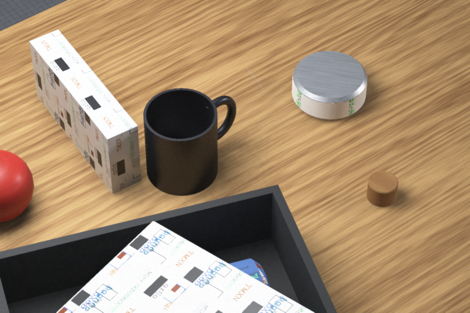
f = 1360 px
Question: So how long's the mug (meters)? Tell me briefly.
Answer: Roughly 0.12 metres at its longest.

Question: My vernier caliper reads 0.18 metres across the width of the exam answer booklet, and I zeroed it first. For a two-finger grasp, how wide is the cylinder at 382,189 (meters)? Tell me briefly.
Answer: Close to 0.03 metres.

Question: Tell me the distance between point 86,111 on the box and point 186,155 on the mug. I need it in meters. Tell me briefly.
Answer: Around 0.12 metres, point to point.

